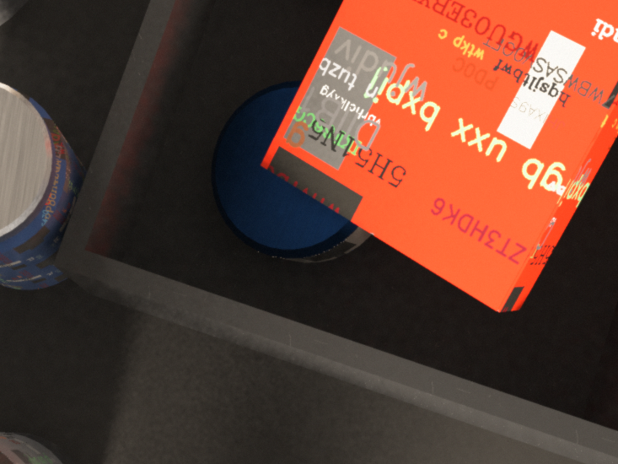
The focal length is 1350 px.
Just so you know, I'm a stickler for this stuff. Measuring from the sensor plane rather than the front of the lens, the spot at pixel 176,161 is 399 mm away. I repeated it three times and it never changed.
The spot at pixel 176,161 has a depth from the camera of 399 mm.
